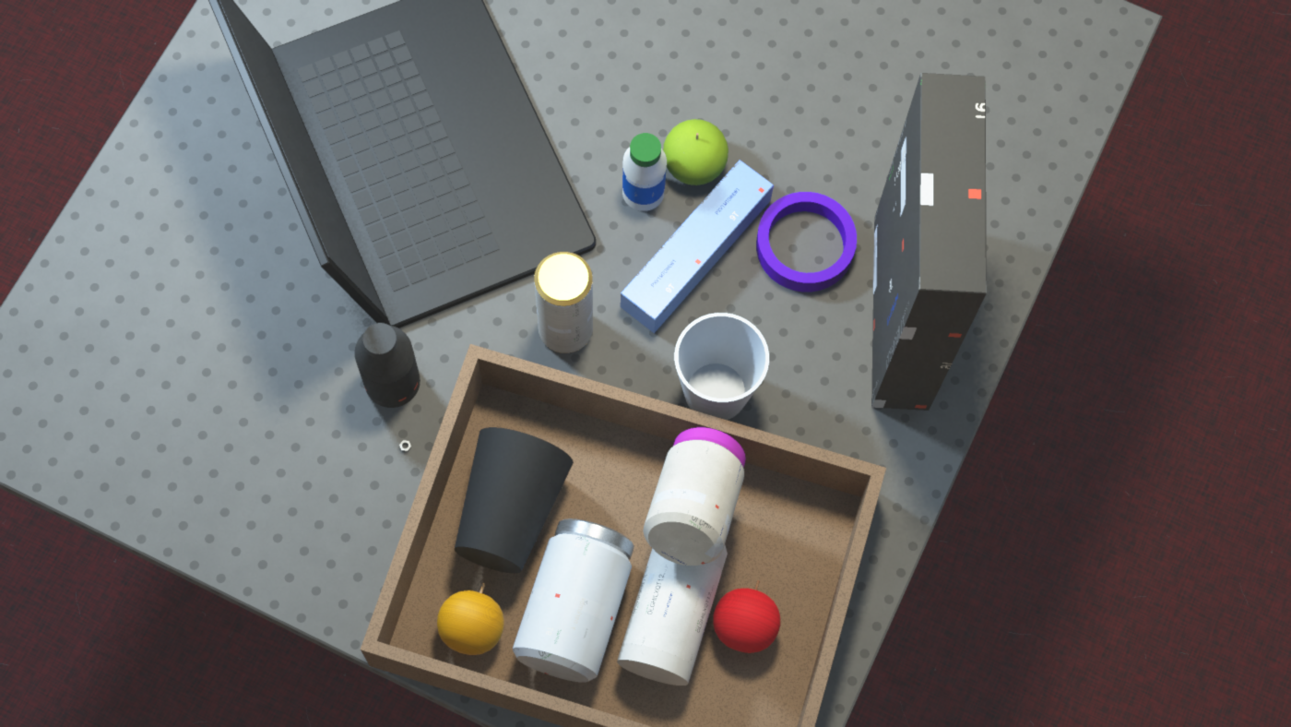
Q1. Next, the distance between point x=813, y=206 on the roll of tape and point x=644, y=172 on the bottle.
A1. About 0.18 meters.

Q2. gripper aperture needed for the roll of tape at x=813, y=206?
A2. About 0.1 meters.

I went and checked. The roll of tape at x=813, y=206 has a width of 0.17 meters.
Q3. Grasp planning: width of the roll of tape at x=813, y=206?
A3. 0.17 meters.

